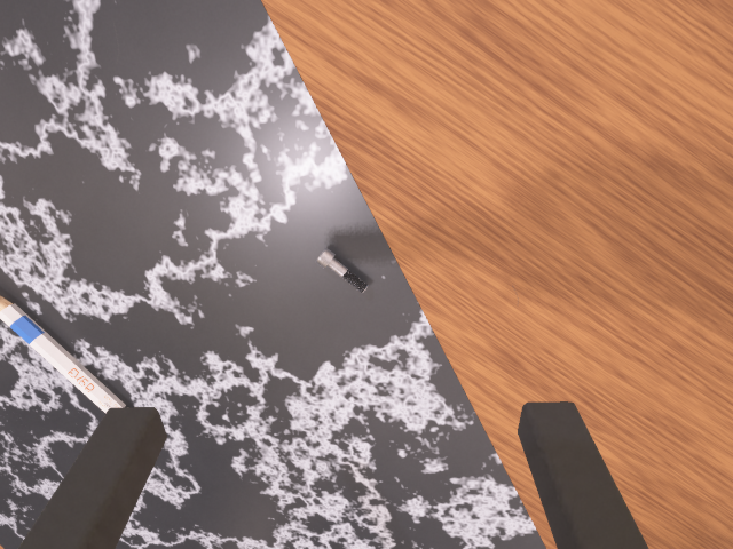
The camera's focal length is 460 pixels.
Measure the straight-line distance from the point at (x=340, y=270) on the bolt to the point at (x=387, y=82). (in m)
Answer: 0.074
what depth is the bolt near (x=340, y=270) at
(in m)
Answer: 0.191
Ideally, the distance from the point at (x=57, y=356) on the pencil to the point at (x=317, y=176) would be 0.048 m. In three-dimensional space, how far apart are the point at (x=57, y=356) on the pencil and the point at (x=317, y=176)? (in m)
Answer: 0.18
